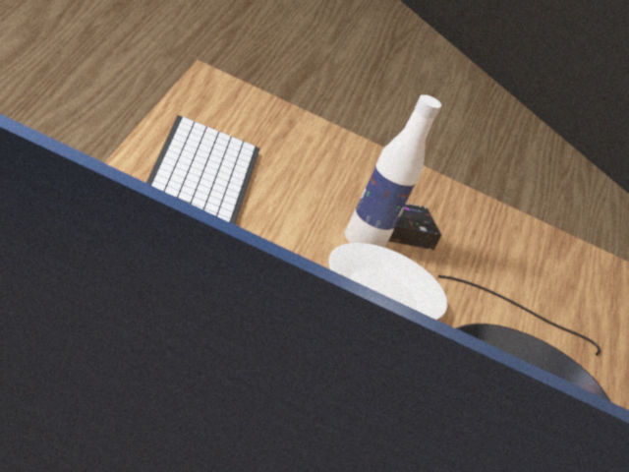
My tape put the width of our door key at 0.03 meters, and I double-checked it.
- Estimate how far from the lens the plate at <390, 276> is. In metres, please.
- Depth: 2.06 meters.
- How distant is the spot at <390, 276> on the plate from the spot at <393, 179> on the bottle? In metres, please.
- It's about 0.13 meters.
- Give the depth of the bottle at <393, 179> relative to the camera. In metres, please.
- Approximately 2.05 meters.
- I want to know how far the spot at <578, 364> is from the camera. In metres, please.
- I'd say 1.97 meters.
